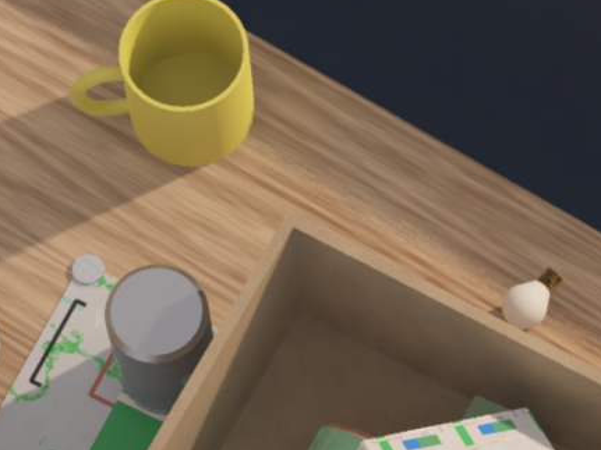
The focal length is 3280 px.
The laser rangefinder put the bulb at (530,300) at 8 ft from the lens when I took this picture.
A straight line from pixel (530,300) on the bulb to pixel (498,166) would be 2 ft long.
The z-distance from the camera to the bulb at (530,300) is 8 ft.
